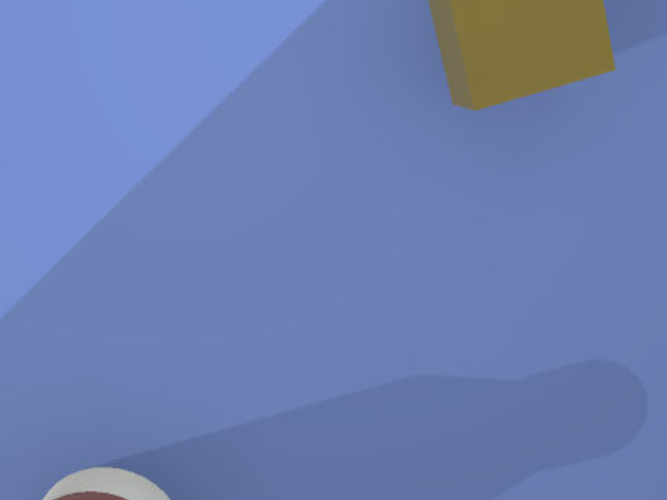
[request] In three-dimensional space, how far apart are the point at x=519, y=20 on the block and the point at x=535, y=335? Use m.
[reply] Somewhere around 0.097 meters.
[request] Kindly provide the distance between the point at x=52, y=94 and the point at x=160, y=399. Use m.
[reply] 0.097 meters
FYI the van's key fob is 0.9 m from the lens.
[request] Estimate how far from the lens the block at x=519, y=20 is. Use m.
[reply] Roughly 0.185 meters.
